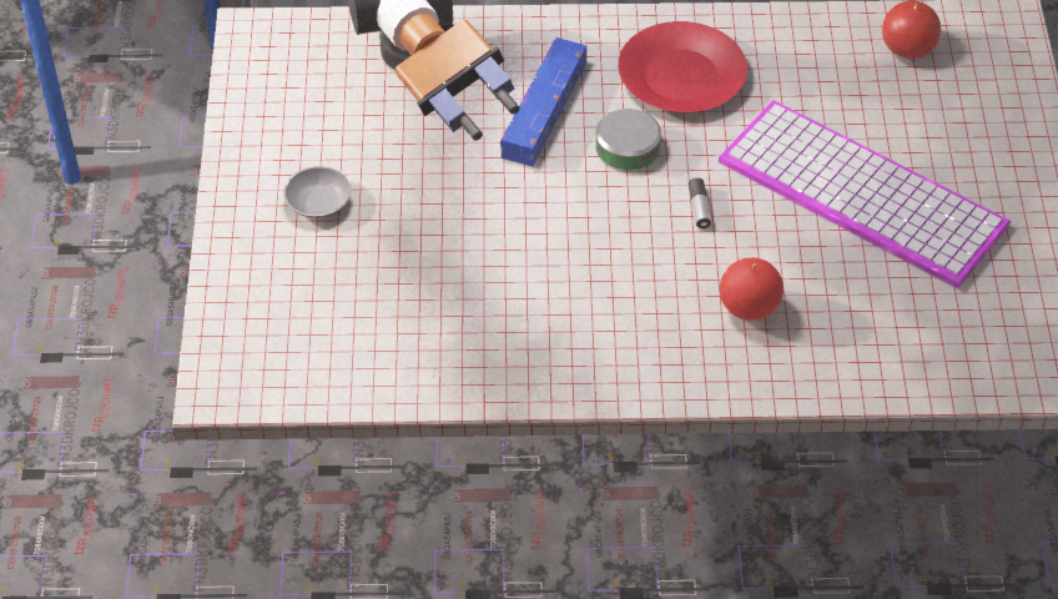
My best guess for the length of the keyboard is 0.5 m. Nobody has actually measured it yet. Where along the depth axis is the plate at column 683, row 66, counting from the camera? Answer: About 3 m.
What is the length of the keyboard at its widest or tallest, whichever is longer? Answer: Estimated 0.4 m.
